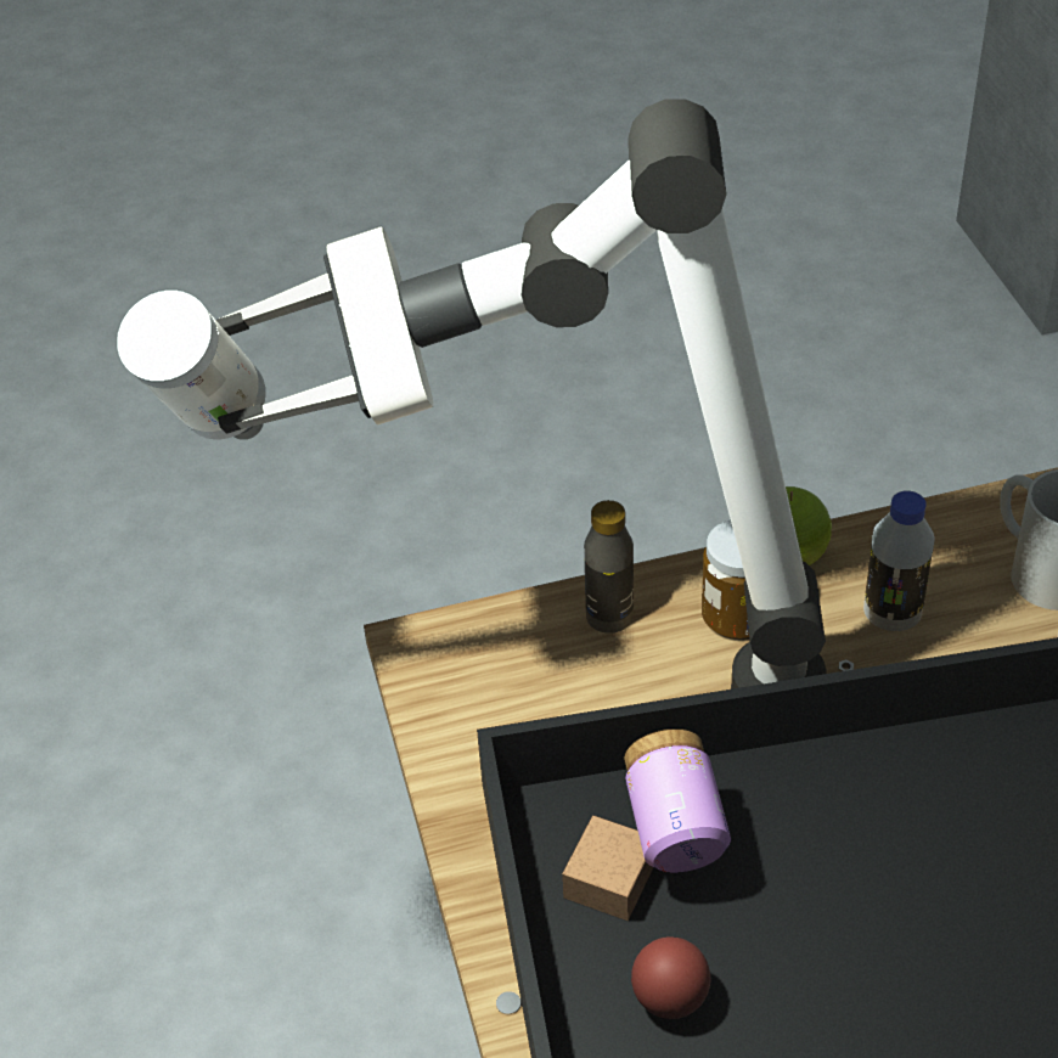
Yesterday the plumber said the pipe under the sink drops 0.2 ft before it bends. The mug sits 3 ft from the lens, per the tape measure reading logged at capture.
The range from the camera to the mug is 3 ft.
